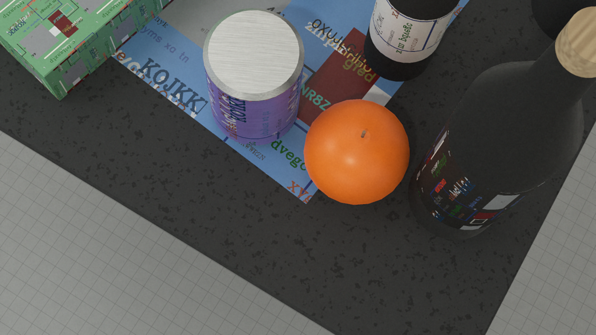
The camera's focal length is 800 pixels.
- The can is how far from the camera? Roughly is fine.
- approximately 23 inches
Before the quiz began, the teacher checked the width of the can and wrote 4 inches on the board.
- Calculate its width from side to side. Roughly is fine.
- 4 inches
